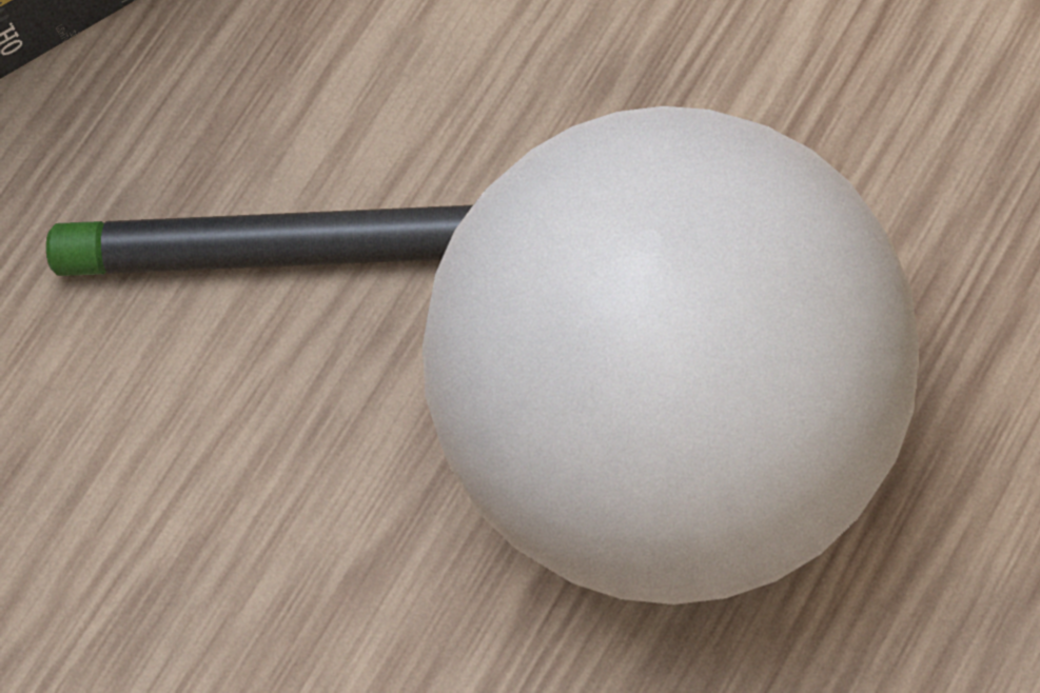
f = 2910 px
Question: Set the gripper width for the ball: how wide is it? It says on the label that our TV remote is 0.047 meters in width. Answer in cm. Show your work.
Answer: Depth ≈ 41.1 cm
Endpoints: (425, 330), (916, 379)
Size in pixels = √((916 - 425)² + (379 - 330)²) = 493 px
Physical size = depth × size in pixels / focal length = 41.1 × 493 / 2910 = 7.0 cm
